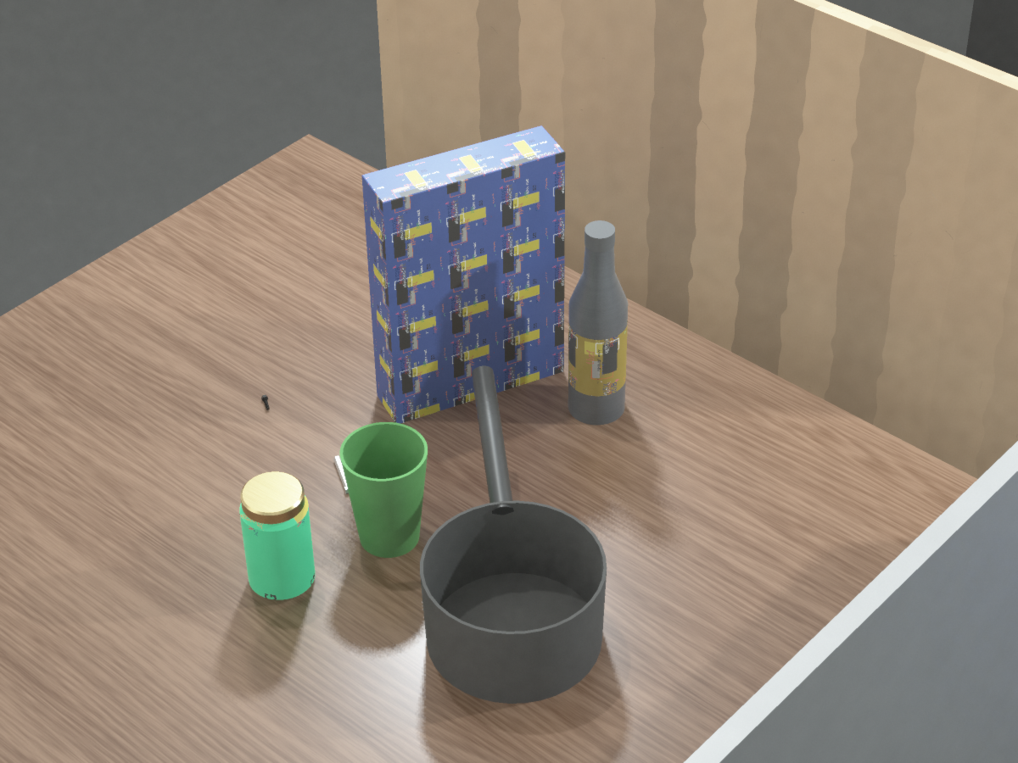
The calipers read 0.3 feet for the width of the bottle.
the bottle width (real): 0.3 feet
